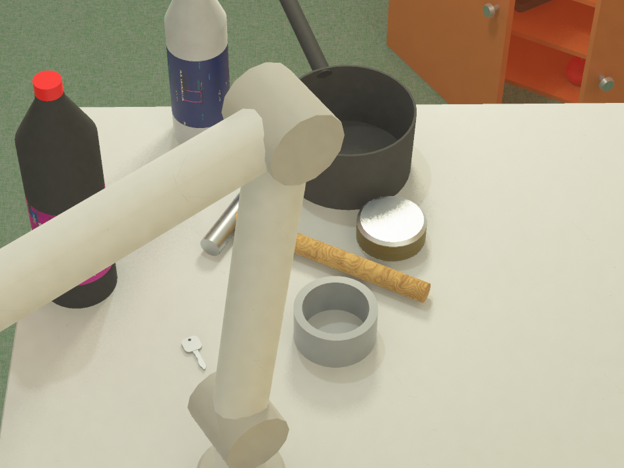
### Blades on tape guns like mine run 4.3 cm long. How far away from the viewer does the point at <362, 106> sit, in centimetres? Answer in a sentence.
Seen from the camera, the point at <362, 106> lies at a depth of 190.1 cm.

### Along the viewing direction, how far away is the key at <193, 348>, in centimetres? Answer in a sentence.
The z-distance from the camera to the key at <193, 348> is 165.6 cm.

